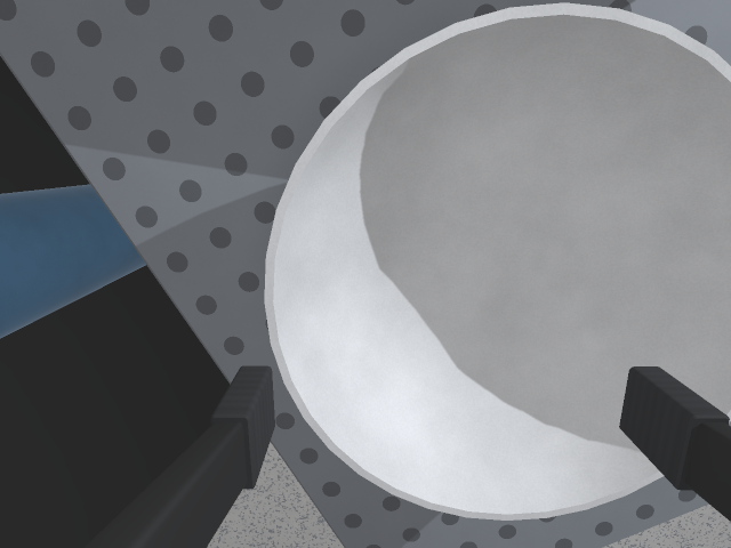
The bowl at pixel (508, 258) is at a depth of 19.1 cm.
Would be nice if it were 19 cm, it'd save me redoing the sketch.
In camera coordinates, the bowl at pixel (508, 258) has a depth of 19.1 cm.
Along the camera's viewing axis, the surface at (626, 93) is 15.1 cm out.
